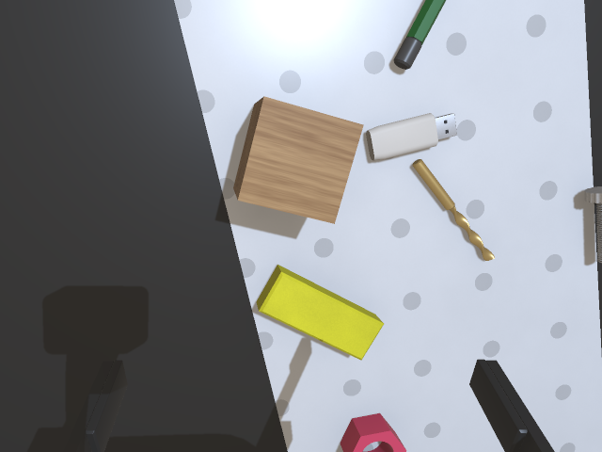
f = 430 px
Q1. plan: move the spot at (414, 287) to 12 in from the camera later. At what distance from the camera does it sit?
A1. 10.4 in

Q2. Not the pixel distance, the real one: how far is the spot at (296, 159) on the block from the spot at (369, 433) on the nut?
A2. 6.9 in

